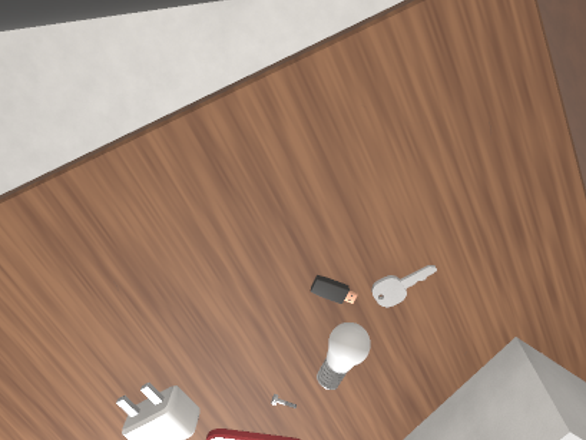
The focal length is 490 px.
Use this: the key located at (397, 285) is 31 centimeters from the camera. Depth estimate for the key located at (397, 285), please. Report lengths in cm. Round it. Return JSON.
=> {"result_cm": 31}
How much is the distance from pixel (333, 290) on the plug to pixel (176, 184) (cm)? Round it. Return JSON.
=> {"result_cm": 12}
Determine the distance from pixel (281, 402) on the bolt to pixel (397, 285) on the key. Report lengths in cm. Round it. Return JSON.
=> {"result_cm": 12}
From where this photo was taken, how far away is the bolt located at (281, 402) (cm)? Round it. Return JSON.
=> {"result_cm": 36}
